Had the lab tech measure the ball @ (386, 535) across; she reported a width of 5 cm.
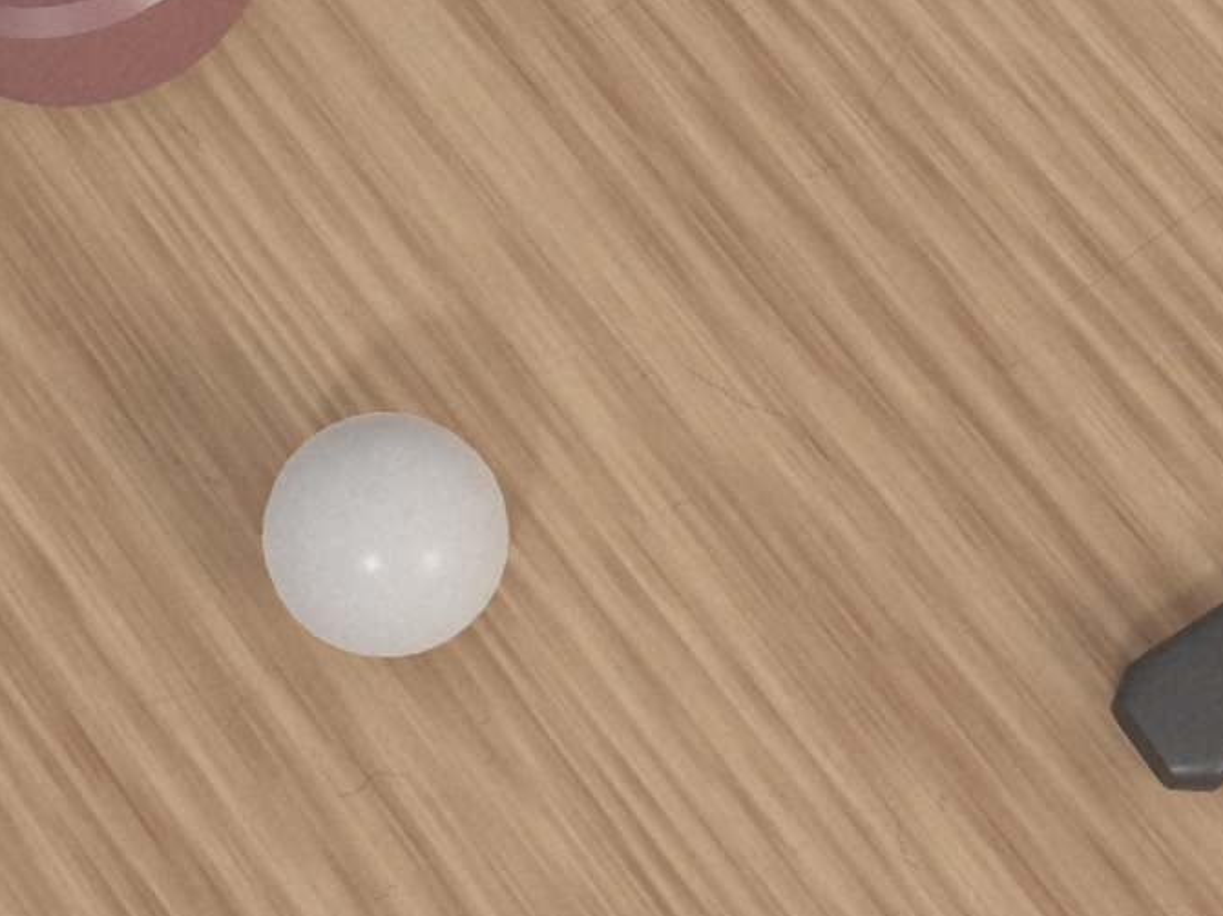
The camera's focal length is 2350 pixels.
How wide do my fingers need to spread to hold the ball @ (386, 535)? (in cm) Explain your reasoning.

Actual span = 5.0 cm (given)
Answer: 5.0 cm
